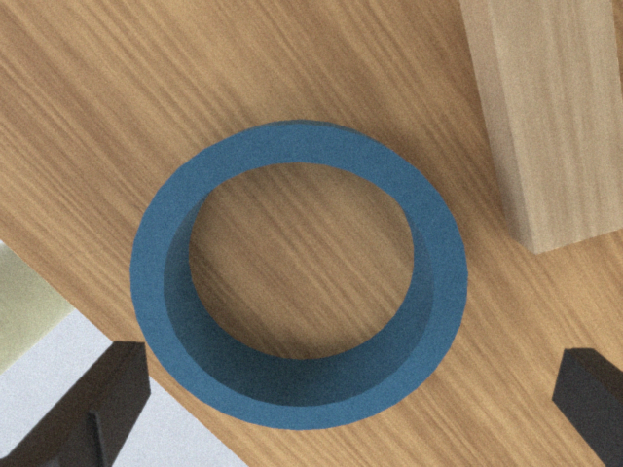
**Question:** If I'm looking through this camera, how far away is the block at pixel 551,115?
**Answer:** around 10.3 cm

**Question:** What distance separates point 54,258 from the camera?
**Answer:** around 13.6 cm

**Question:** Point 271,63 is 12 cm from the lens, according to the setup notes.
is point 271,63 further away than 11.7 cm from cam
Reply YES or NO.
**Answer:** YES

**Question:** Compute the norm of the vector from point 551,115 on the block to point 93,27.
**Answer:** around 13.1 cm

